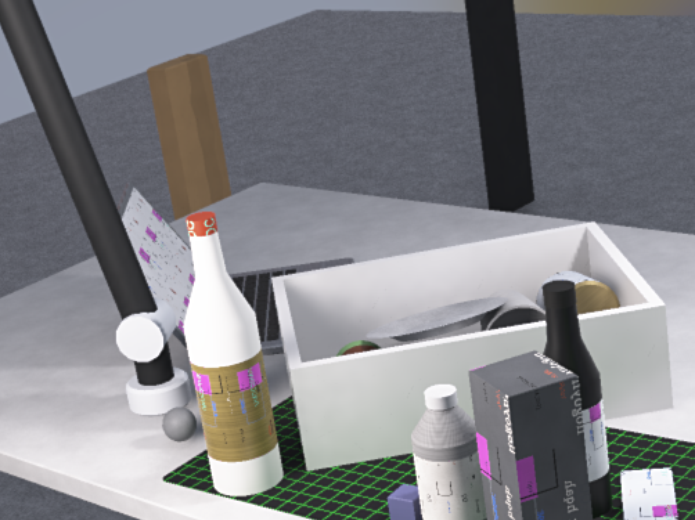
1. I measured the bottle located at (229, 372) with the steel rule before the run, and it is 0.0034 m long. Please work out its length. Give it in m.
It looks closer to 0.31 m, so I'd double-check that 0.0034 m.
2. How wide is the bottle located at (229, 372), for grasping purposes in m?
0.07 m
